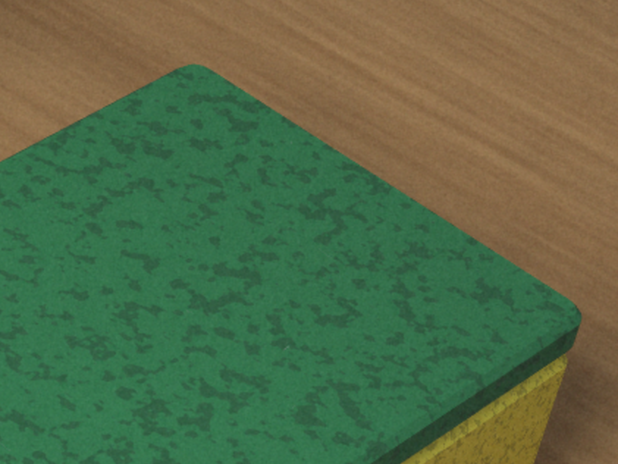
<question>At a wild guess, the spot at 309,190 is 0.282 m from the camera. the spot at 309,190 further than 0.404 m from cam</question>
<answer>yes</answer>
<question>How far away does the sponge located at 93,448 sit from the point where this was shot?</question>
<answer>~0.472 m</answer>
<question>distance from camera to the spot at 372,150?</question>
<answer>~0.598 m</answer>
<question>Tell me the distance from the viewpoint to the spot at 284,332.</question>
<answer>~0.497 m</answer>
